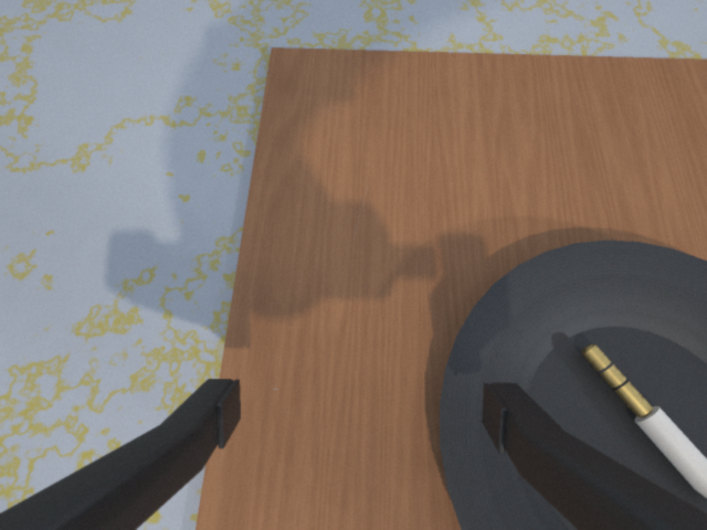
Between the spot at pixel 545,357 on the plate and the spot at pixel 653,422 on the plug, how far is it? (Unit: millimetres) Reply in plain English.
It's about 40 mm.
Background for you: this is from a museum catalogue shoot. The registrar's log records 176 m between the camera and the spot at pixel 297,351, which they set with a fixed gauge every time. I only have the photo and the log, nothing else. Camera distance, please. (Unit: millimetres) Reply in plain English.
Roughly 176 mm. The 176 m figure must have the wrong number or unit.
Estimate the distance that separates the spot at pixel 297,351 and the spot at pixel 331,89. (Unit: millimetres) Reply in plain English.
Approximately 140 mm.
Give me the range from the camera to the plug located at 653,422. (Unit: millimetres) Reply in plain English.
152 mm or so.
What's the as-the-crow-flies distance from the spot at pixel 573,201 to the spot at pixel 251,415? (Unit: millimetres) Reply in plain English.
That's roughly 173 mm.
